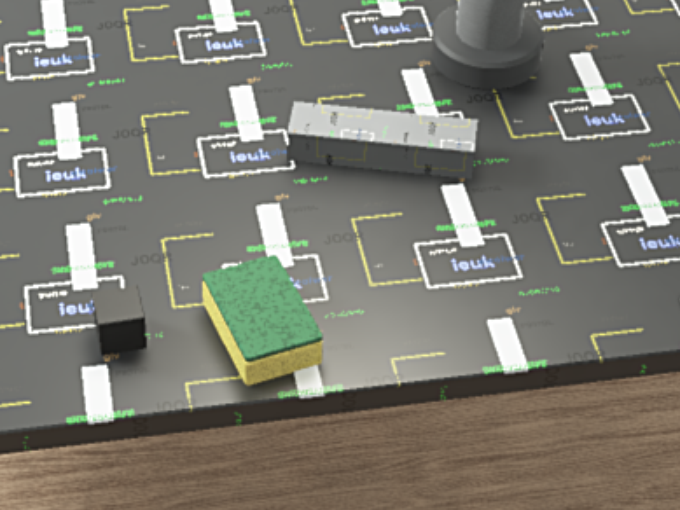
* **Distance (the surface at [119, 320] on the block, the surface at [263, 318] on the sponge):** 0.12 metres
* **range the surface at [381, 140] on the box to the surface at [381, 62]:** 0.17 metres
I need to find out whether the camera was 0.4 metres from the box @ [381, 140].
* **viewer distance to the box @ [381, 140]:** 1.7 metres
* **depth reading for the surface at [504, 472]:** 2.25 metres
